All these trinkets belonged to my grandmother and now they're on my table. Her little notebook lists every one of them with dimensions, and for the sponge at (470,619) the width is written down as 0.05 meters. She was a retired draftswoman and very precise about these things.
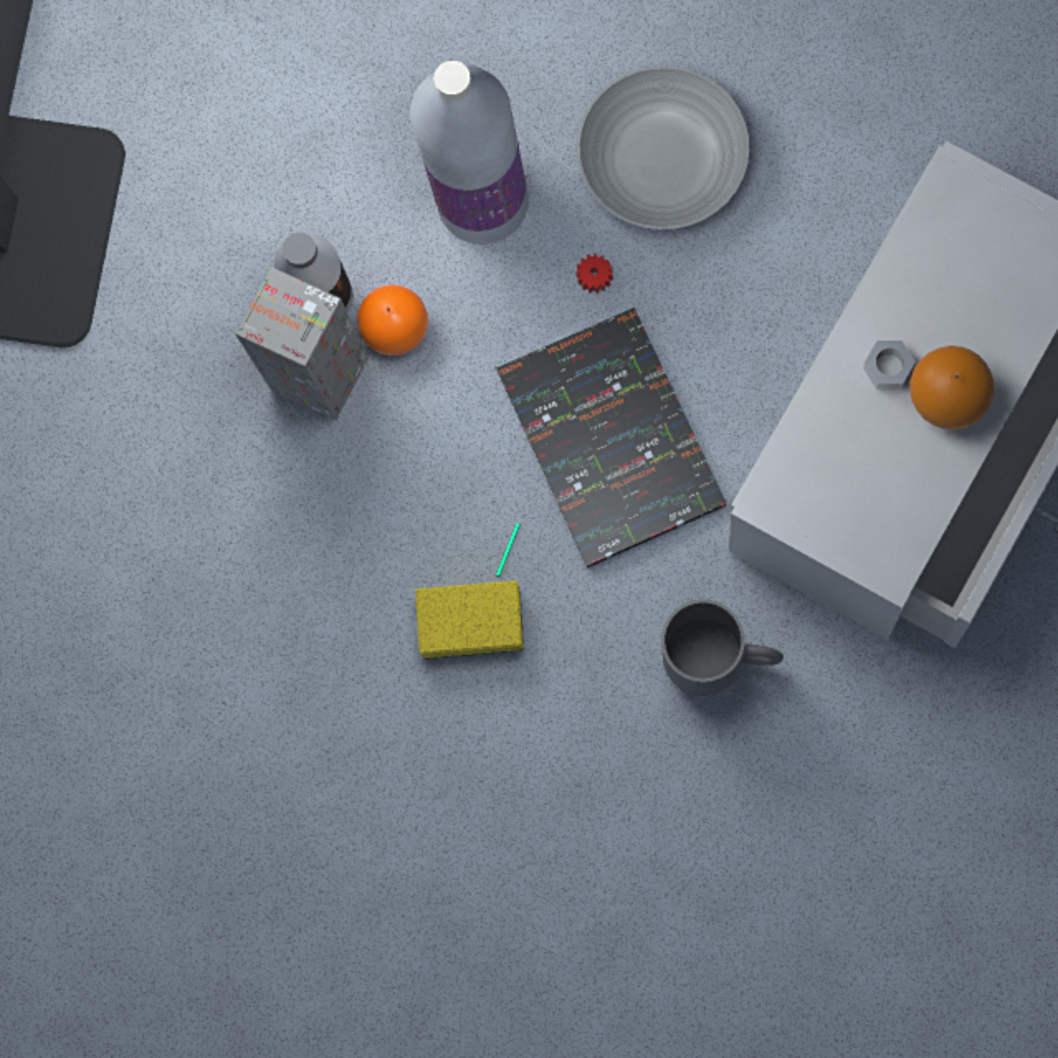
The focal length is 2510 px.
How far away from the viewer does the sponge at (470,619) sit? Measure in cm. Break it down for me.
True size ~ 5.0 cm (your figure)
Edge pixels: (466, 584), (472, 653)
Apparent size = sqrt((472 - 466)**2 + (653 - 584)**2) = 69 px
Depth = focal length * true size / apparent size = 2510 * 5.0 / 69 = 181.9 cm
